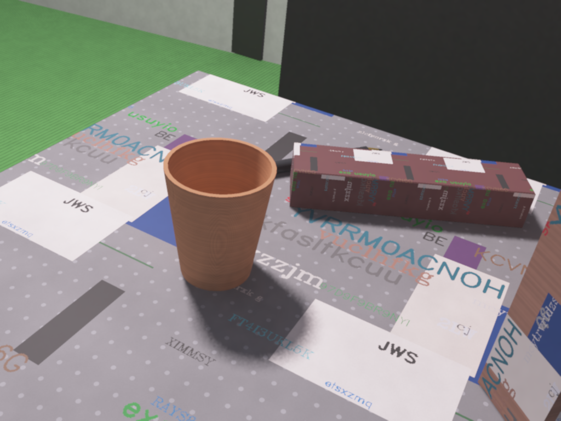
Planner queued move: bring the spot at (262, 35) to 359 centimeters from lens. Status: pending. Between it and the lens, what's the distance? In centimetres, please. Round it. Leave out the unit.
316

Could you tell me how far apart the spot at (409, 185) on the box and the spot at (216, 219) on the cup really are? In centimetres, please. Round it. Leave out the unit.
20

